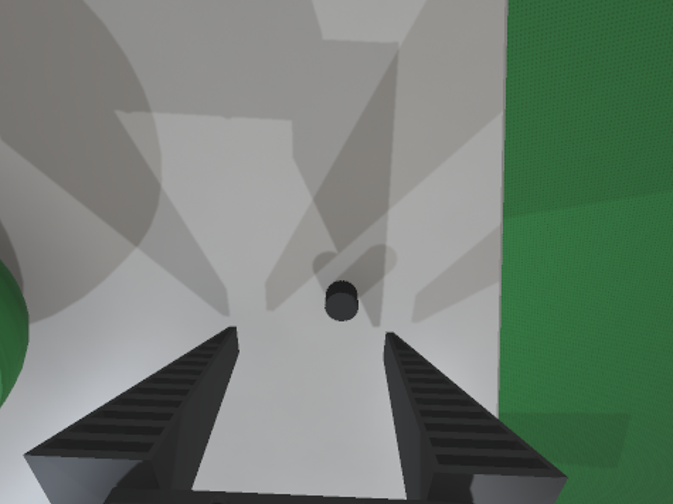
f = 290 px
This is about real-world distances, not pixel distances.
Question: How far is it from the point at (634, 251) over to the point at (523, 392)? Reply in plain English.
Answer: 686 millimeters or so.

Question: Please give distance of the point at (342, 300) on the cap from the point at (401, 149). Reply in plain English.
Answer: About 69 millimeters.

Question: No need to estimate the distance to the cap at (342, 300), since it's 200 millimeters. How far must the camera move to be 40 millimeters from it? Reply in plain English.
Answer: It works out to 160 millimeters.

